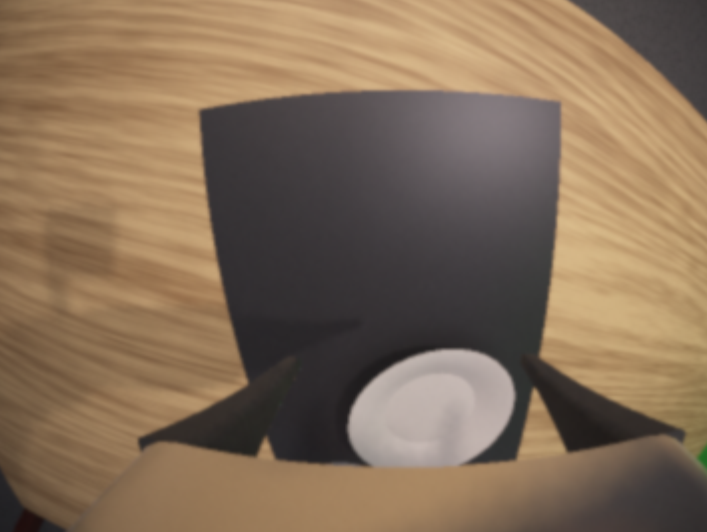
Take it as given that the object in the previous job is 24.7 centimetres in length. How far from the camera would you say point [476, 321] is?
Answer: 28.1 centimetres
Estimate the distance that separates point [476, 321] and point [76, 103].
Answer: 37.5 centimetres
